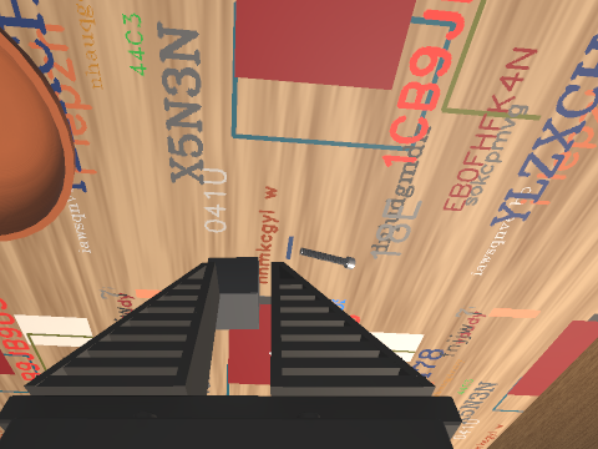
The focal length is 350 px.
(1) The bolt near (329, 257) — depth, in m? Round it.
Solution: about 0.18 m
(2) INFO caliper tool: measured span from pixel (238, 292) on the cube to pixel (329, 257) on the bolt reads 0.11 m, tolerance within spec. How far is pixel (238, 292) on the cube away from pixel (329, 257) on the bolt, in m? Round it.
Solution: 0.11 m
